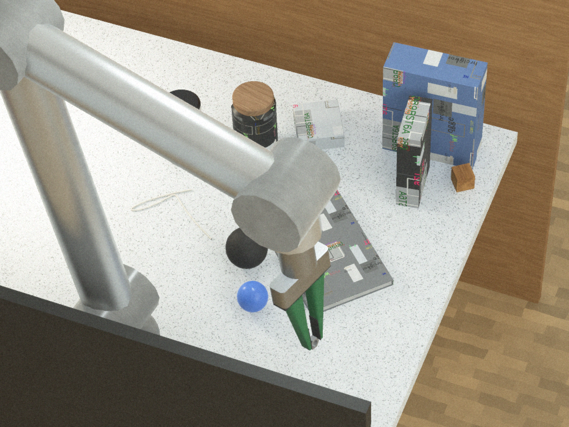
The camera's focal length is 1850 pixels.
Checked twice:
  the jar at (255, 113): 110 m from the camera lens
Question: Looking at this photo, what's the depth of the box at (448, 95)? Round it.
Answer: Maybe 2.9 m.

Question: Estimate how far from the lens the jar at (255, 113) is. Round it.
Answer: I think there's been a mix-up: it looks like 2.9 m, not 110 m.

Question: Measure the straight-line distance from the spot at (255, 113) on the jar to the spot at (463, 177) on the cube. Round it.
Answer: That's roughly 0.3 m.

